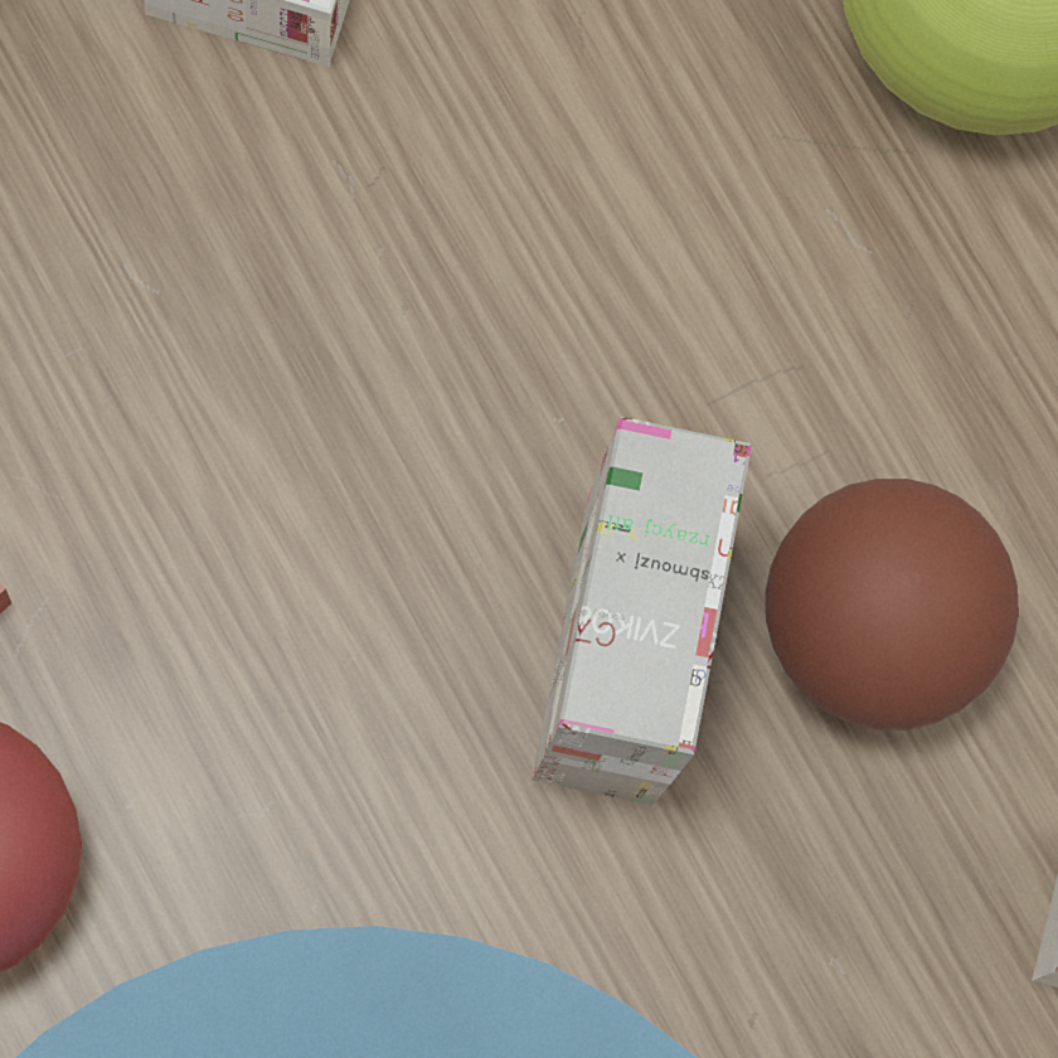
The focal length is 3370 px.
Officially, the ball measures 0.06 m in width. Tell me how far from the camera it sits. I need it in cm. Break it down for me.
Actual size: about 6.0 cm (as stated)
Endpoints: (766, 604), (1018, 604)
Size in the image = 1018 - 766 = 252 px
Depth = focal length * actual size / size in the image = 3370 * 6.0 / 252 = 80.2 cm
